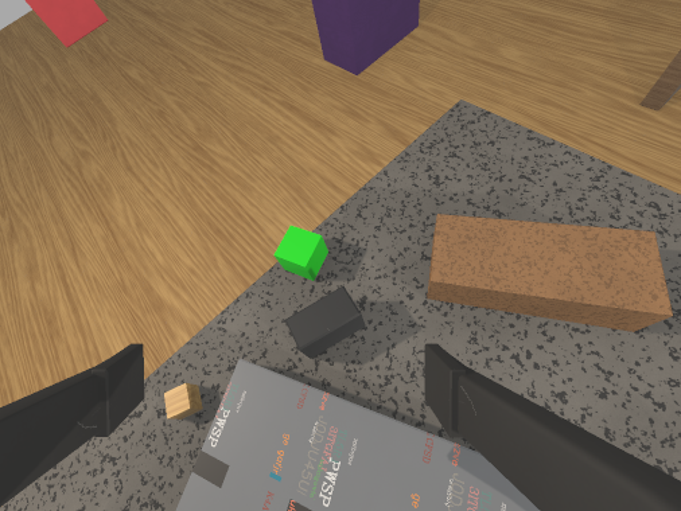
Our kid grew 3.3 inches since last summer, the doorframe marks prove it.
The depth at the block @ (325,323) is 8.7 inches.
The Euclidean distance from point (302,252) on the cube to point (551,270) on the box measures 6.2 inches.
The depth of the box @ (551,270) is 8.4 inches.
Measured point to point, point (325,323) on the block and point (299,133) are 53.2 inches apart.
